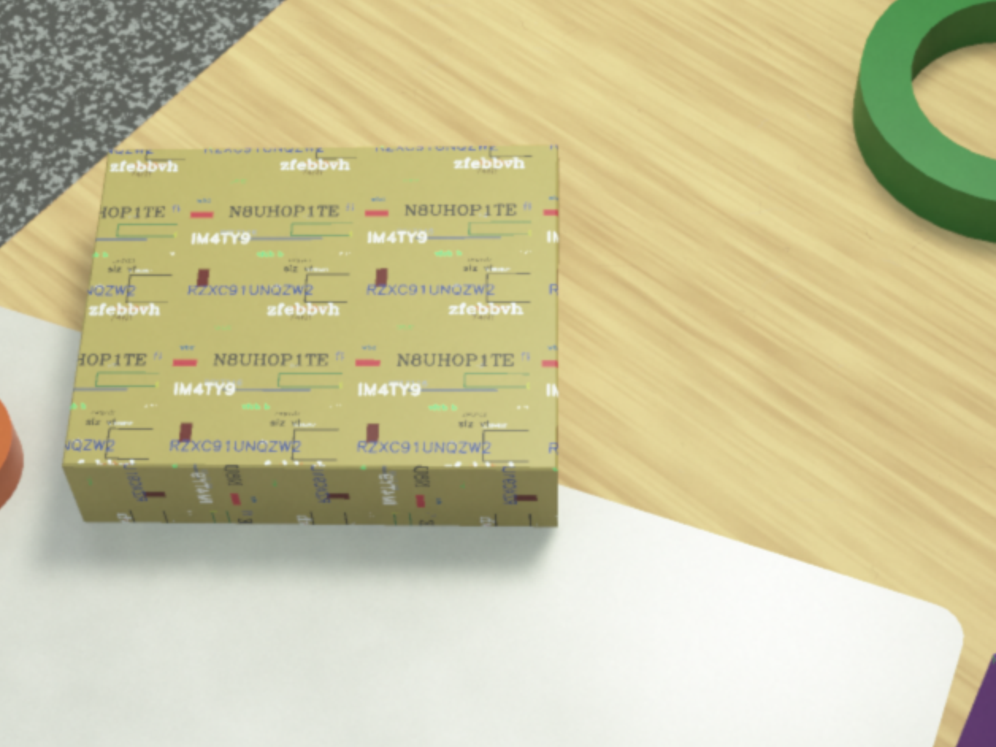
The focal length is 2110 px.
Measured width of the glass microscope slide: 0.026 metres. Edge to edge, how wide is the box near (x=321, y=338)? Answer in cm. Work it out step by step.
Distance ≈ 70.7 cm
Edges: (81, 335), (557, 335)
Size in the image = 557 − 81 = 476 px
Real size = distance × size in the image ÷ focal length = 70.7 × 476 ÷ 2110 = 15.9 cm
